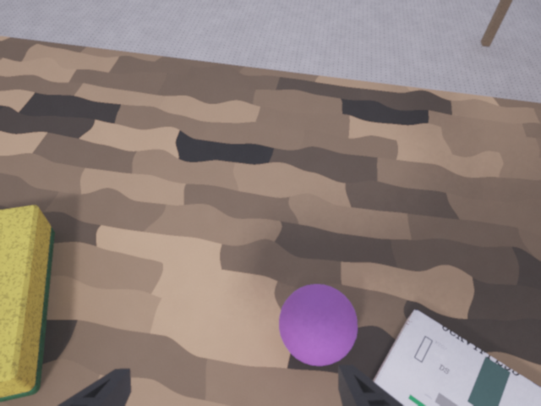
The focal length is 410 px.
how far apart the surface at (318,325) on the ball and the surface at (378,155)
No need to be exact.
18cm
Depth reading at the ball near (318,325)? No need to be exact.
20cm
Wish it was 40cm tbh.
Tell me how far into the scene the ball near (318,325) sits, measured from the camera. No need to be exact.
20cm
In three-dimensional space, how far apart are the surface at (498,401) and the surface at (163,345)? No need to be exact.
18cm
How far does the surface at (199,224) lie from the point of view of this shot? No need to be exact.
29cm
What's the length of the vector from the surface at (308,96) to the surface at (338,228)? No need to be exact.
15cm
